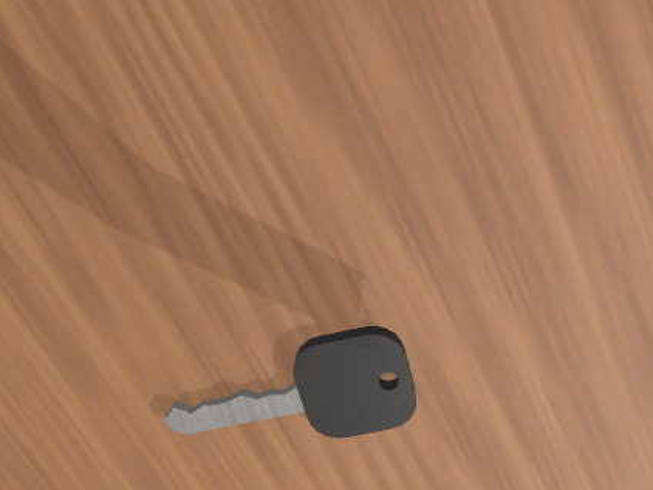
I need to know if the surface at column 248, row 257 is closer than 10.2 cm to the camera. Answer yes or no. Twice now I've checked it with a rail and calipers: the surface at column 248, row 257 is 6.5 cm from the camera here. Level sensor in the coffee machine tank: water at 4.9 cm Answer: Yes.
